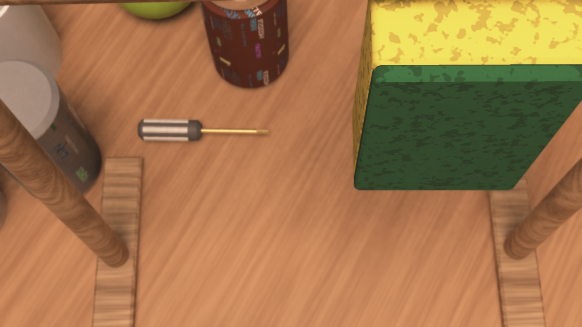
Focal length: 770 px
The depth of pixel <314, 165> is 617 millimeters.
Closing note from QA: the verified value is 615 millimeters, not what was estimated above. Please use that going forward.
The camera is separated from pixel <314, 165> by 615 millimeters.
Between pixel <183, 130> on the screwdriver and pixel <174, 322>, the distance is 149 millimeters.
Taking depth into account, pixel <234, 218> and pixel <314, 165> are 76 millimeters apart.
